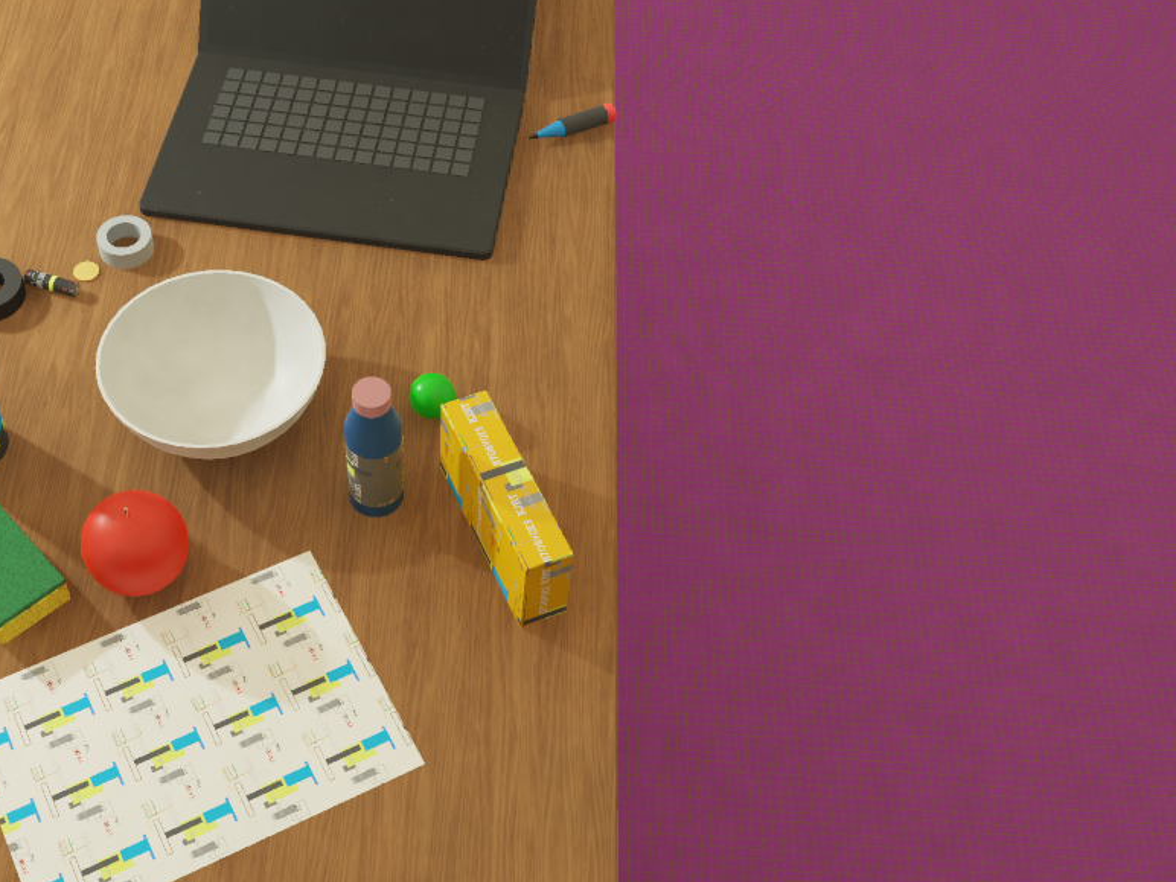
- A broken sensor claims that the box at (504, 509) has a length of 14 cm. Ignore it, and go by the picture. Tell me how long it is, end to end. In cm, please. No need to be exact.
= 19
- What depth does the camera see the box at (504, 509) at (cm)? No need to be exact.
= 121
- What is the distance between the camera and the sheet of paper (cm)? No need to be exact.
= 119
